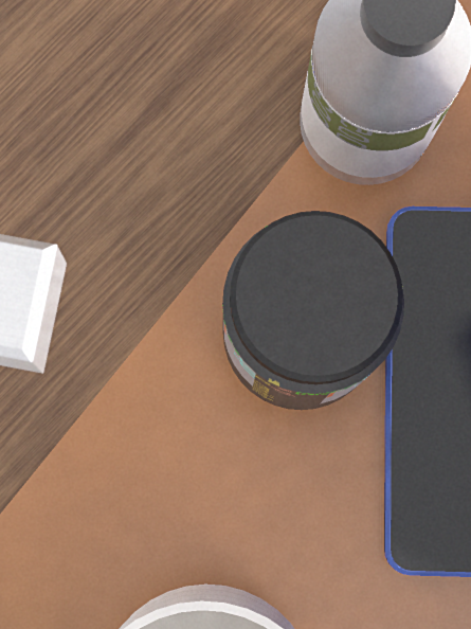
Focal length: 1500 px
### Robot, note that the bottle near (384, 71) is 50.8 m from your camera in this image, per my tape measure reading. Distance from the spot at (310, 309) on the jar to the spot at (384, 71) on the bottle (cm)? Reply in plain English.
That's roughly 8.5 cm.

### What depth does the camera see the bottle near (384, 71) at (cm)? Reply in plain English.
I think there's been a mix-up: it looks like 50.8 cm, not 50.8 m.

